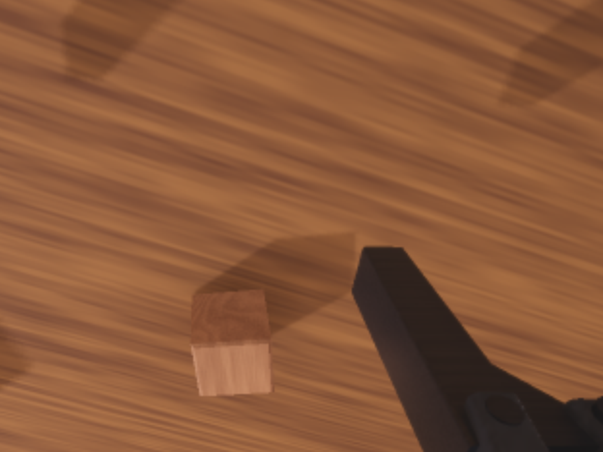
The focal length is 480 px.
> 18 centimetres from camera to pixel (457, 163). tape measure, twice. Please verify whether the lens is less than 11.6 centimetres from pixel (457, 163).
no
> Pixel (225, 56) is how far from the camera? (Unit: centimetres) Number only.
14.4
